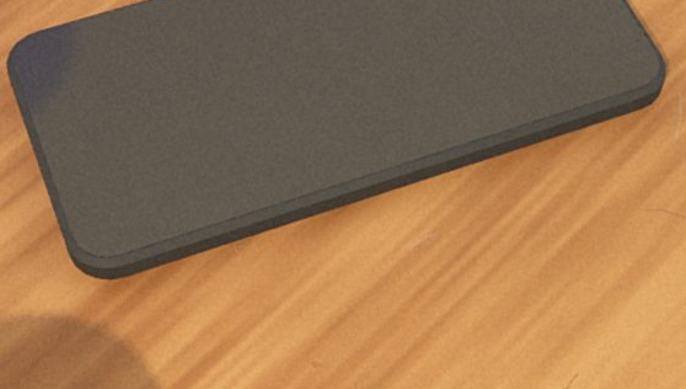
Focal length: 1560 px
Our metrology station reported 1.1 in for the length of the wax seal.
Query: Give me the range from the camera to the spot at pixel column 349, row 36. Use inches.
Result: About 15.1 in
